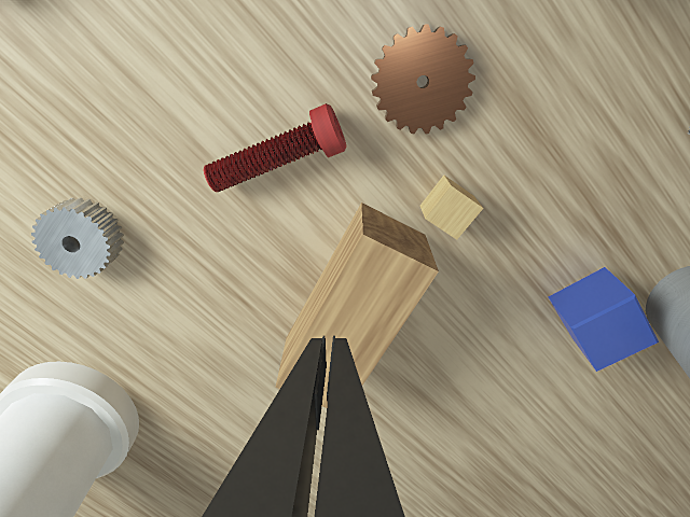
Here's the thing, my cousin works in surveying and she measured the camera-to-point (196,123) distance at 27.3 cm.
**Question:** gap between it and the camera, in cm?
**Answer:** 27.3 cm

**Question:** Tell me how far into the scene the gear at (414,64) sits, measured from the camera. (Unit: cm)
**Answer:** 25.1 cm

